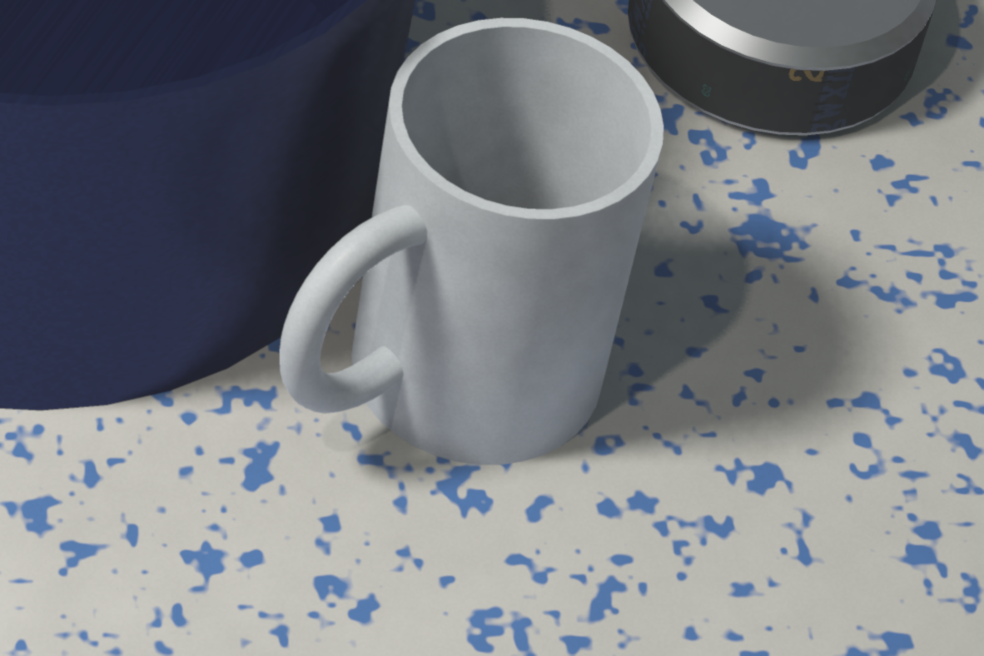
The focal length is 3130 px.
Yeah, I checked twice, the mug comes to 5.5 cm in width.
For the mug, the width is 5.5 cm.
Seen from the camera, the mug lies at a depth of 61.9 cm.
